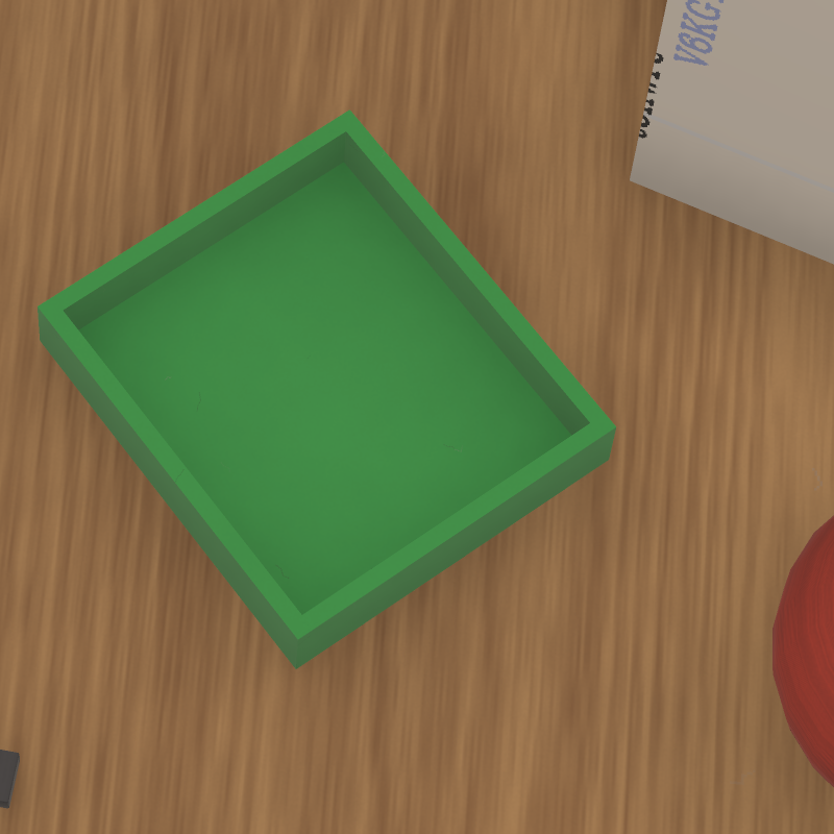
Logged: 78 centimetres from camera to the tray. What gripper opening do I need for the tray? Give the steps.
Depth ~ 78.0 cm (your figure)
Opposite edges: (167, 504), (478, 262)
Size in the image = sqrt((478 - 167)**2 + (504 - 262)**2) = 394 px
Focal length ~ 3980 px
True size = depth * size in the image / focal length = 78.0 * 394 / 3980 = 7.7 cm
